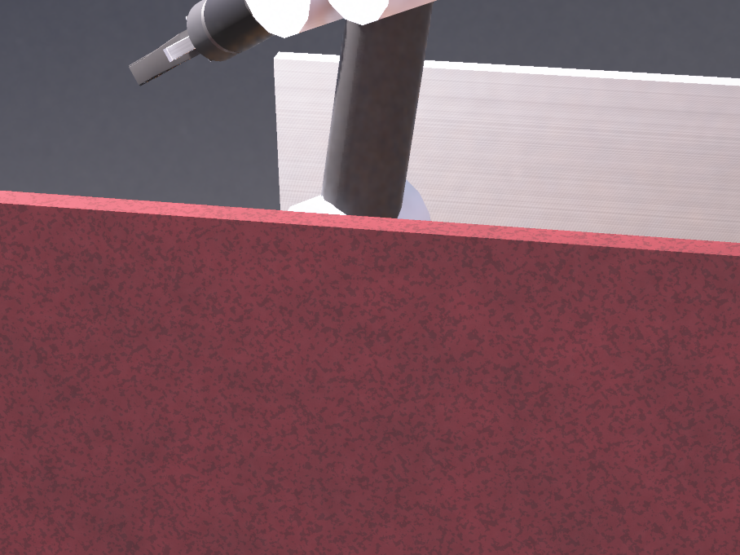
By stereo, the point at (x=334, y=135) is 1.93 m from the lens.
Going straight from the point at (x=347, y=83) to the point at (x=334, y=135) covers 0.04 m.
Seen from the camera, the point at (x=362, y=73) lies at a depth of 1.89 m.
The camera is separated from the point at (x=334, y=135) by 1.93 m.
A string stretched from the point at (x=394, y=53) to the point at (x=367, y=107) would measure 0.04 m.
